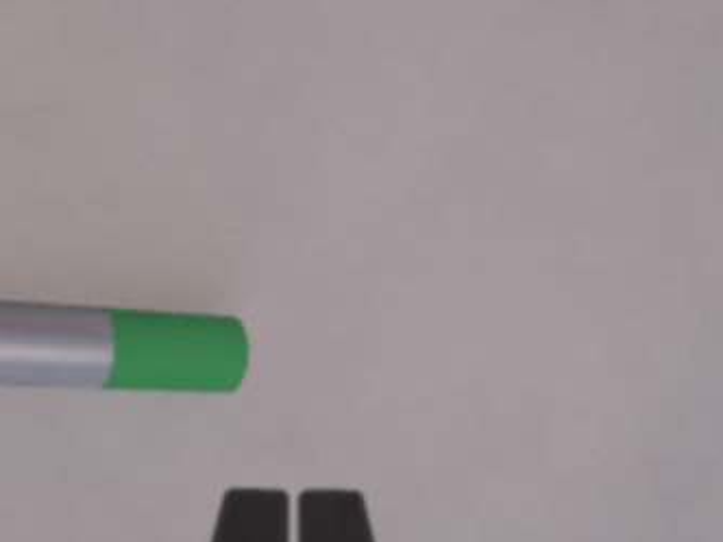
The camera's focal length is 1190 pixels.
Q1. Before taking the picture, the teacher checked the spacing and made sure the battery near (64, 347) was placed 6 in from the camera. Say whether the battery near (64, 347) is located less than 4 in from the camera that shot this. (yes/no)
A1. no

